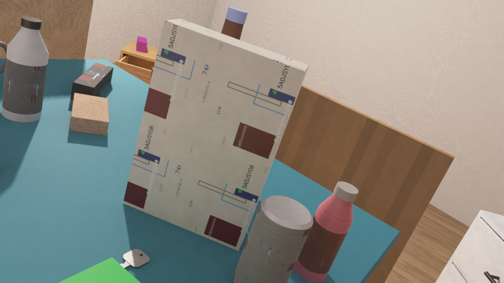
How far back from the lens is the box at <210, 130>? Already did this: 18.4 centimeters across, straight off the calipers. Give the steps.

Physical size = 18.4 cm (from the question)
Edges: (144, 109), (274, 158)
Apparent size = sqrt((274 - 144)^2 + (158 - 109)^2) = 139 px
Focal length ≈ 410 px
Depth = focal length * physical size / apparent size = 410 * 18.4 / 139 = 54.3 cm
